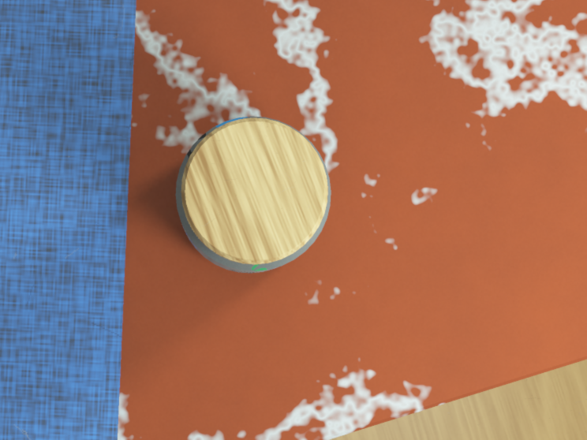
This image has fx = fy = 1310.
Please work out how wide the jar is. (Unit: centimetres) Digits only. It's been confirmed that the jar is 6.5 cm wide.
6.5

